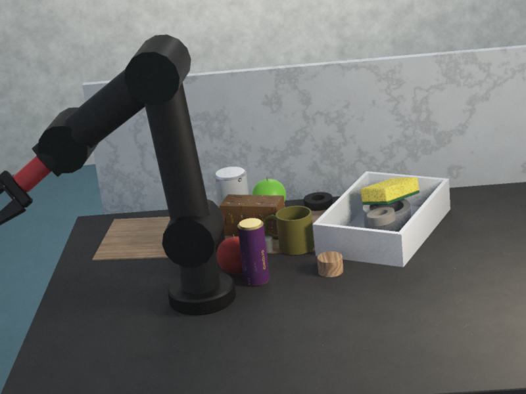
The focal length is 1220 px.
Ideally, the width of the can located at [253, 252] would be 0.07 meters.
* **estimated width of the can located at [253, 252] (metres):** 0.05
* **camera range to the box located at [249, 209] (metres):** 2.71
